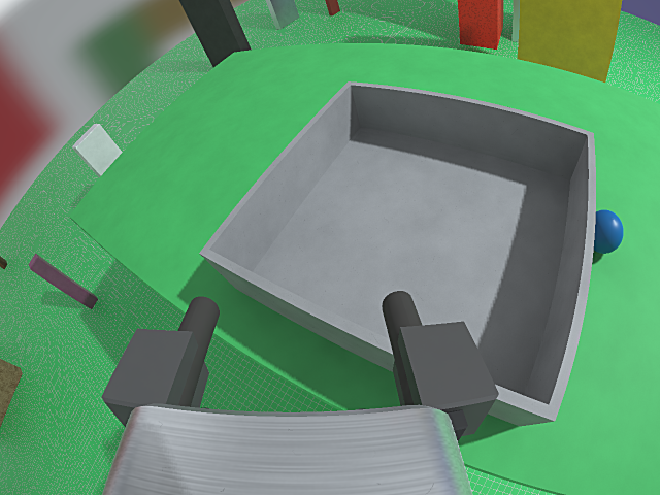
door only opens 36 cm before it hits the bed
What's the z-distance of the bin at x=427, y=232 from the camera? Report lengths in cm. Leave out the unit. 30.9
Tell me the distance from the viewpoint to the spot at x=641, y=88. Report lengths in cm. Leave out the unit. 118.9
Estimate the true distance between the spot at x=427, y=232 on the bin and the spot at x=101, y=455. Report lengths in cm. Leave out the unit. 137.5
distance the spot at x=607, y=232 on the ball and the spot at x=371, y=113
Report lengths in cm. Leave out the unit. 31.2
